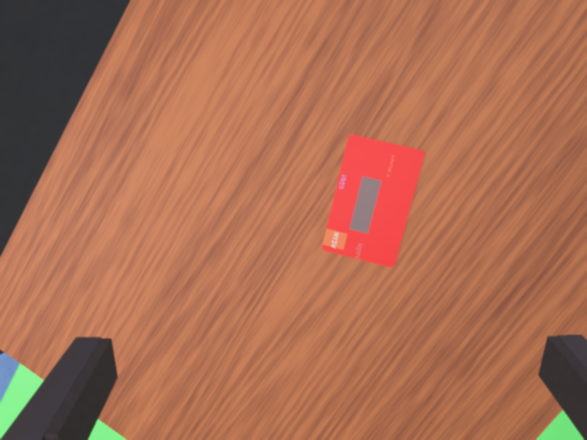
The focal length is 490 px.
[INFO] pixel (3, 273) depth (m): 0.41
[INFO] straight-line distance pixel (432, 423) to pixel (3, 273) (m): 0.37
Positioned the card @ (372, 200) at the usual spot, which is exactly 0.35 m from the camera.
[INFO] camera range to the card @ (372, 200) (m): 0.35
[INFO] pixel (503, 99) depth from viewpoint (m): 0.33
